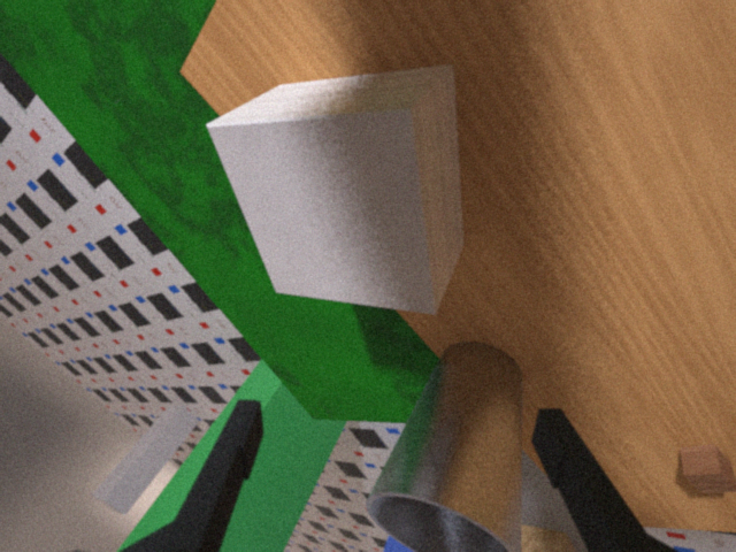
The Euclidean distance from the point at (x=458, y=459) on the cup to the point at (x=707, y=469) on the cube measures 14.9cm.
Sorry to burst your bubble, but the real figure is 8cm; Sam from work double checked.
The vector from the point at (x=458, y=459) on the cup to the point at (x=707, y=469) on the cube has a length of 8cm.
